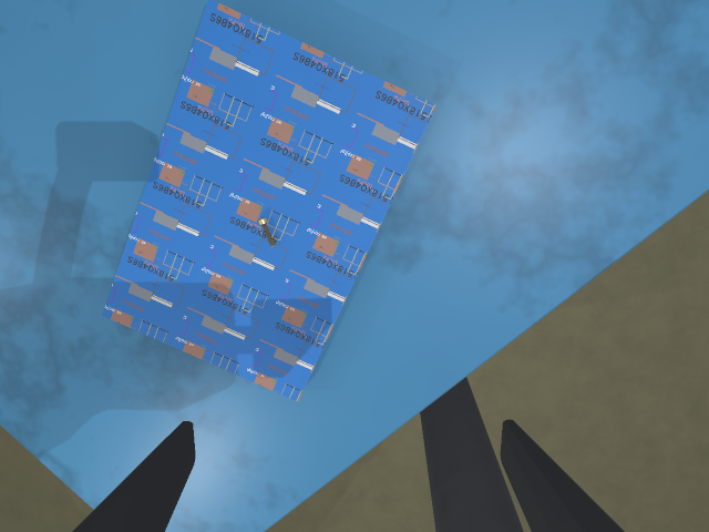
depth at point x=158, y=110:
34.7 centimeters.
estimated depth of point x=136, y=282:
35.7 centimeters.
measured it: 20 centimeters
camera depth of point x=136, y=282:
20 centimeters.
